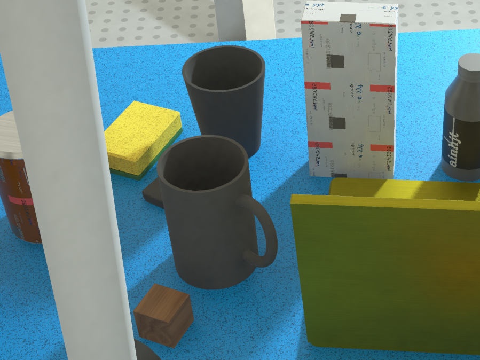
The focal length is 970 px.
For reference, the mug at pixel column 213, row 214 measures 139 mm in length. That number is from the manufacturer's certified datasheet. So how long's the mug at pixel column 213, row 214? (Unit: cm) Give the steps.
Real span ≈ 13.9 cm (from the question)
No estimate is needed, so the answer is 13.9 cm.
